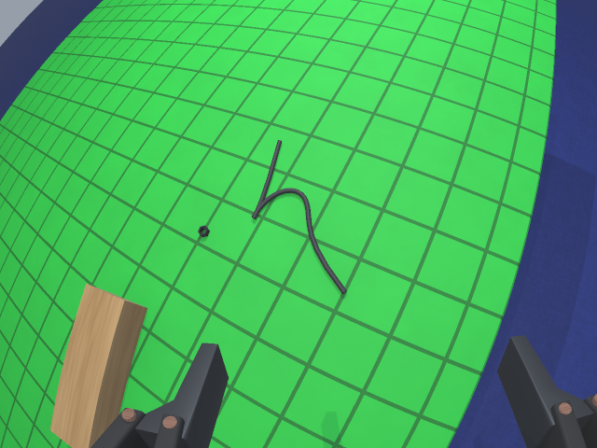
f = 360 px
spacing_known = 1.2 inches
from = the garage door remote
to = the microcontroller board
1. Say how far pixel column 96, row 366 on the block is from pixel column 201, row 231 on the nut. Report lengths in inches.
6.5 inches
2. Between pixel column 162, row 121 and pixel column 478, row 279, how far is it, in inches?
15.5 inches
